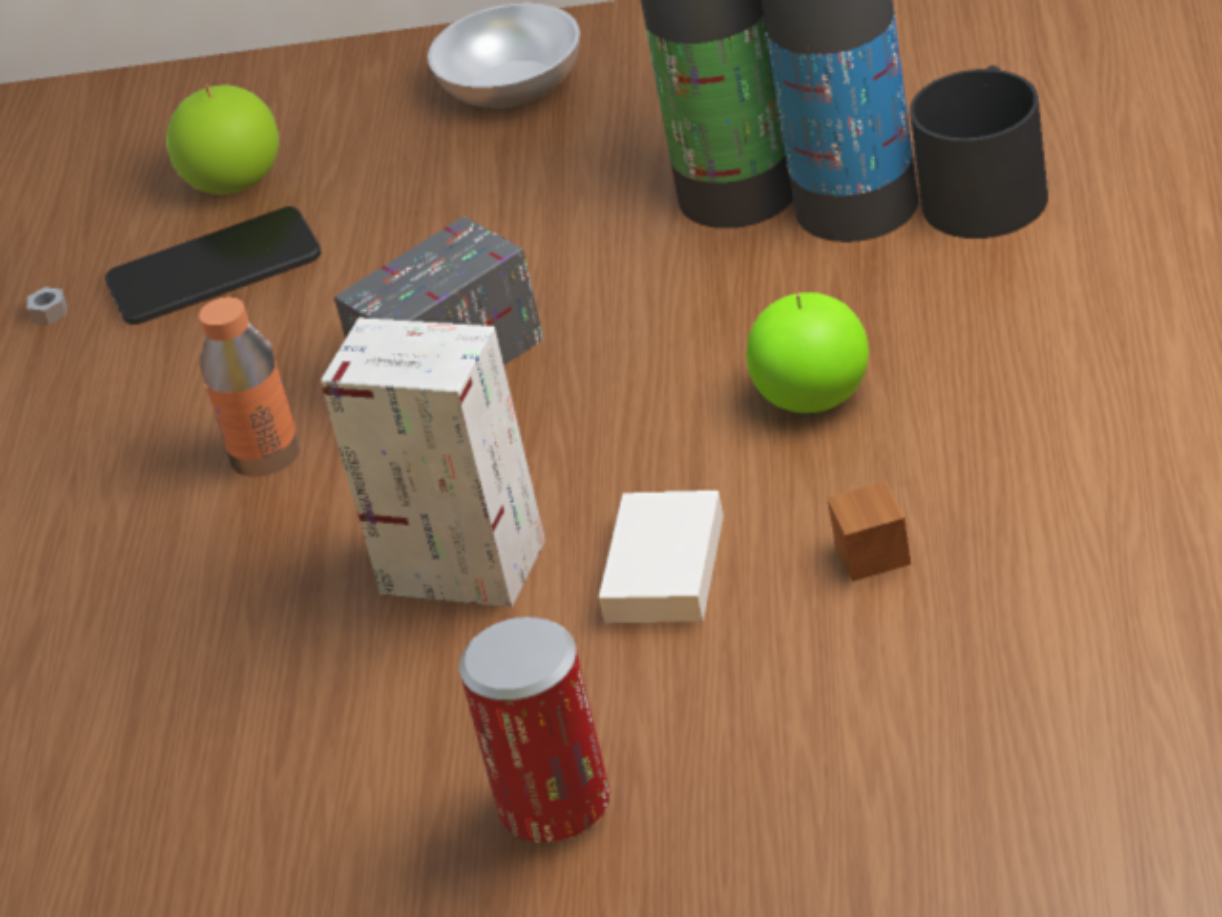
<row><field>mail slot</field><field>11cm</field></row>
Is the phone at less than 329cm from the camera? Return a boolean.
true
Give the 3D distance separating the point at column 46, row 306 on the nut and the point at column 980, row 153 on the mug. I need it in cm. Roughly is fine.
About 69cm, straight-line.
